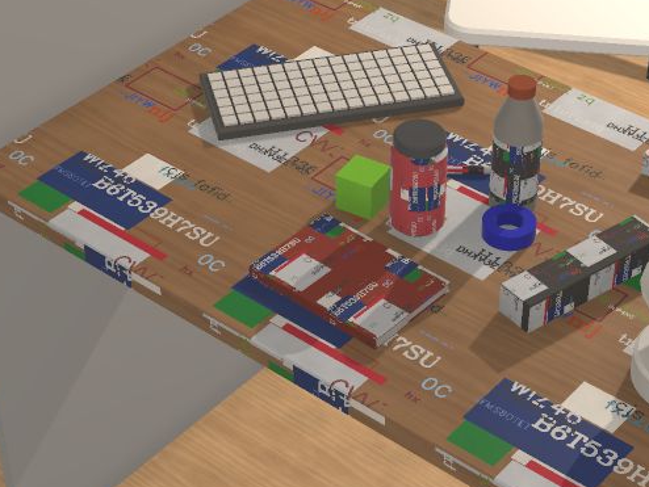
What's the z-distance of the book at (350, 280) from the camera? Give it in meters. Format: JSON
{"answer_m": 1.69}
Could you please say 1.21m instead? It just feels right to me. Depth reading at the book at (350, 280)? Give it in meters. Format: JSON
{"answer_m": 1.69}
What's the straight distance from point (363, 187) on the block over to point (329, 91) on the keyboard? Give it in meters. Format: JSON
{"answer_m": 0.23}
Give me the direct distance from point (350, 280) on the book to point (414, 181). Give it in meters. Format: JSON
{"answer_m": 0.13}
